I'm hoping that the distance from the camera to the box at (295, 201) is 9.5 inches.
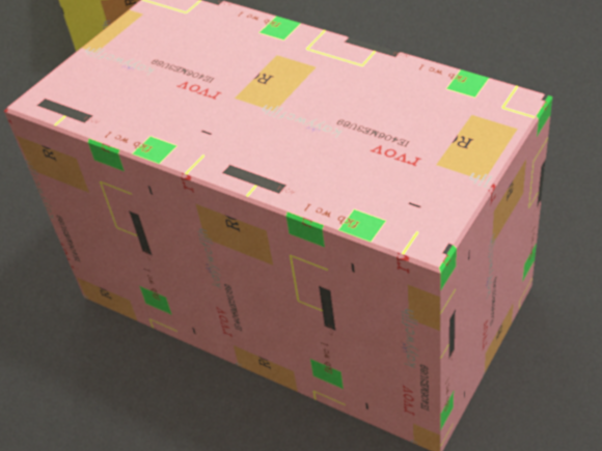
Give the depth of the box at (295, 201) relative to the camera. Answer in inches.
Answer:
I'd estimate 8.5 inches.
